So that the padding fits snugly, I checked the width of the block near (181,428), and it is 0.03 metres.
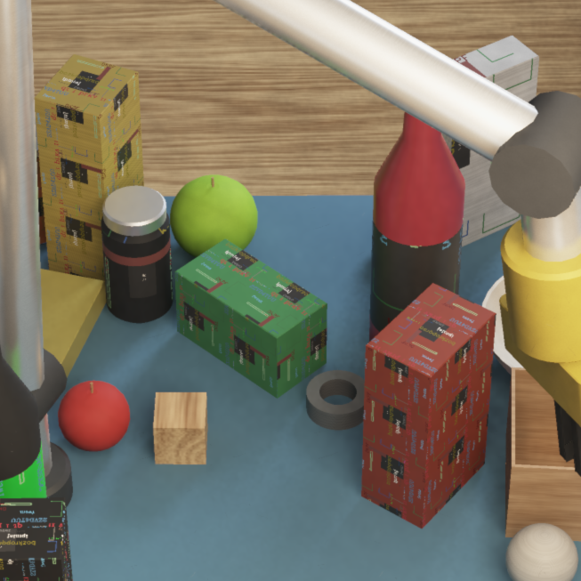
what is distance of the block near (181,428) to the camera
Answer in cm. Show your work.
Real size ≈ 3.0 cm (given)
Endpoints: (153, 428), (206, 428)
Apparent size = 206 − 153 = 53 px
Focal length ≈ 2340 px
Distance = focal length × real size / apparent size = 2340 × 3.0 / 53 = 132.5 cm
